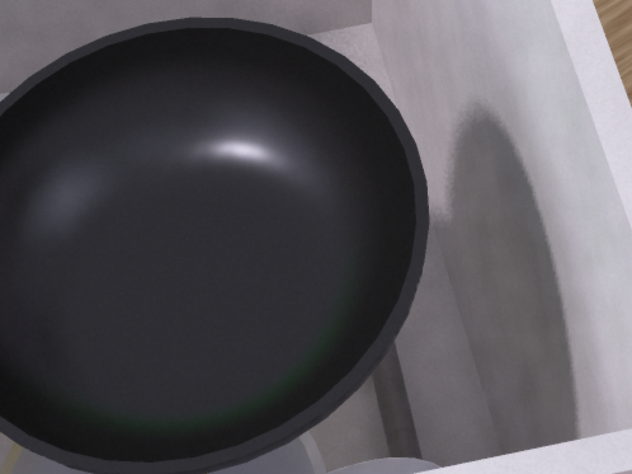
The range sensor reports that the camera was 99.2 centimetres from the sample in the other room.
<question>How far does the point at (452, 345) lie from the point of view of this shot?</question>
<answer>The point at (452, 345) sits about 78.2 centimetres away.</answer>
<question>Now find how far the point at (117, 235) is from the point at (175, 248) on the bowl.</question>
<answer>Around 1.6 centimetres.</answer>
